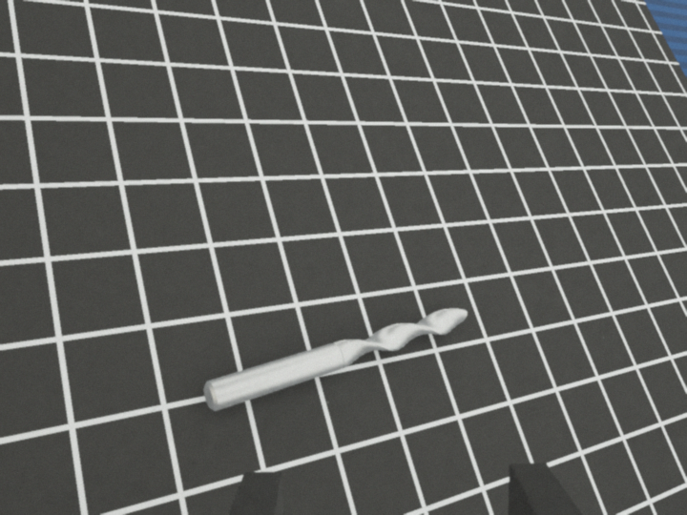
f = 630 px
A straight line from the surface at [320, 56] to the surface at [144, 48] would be 0.085 metres long.
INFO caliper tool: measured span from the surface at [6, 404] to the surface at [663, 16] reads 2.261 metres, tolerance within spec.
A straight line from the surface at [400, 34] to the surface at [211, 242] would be 0.181 metres long.
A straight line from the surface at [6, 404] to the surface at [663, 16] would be 2.261 metres long.
